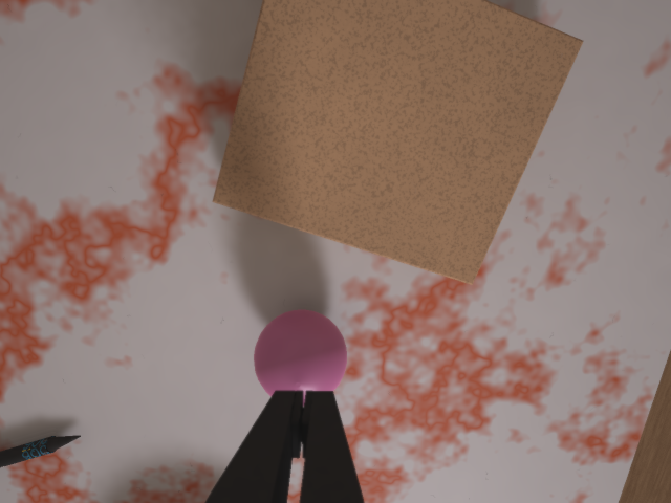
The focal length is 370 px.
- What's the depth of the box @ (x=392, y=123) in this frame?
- about 129 mm
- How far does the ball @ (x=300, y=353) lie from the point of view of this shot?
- about 141 mm
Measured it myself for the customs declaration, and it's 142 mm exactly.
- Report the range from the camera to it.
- 142 mm
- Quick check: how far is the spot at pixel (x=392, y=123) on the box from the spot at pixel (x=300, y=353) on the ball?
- about 92 mm
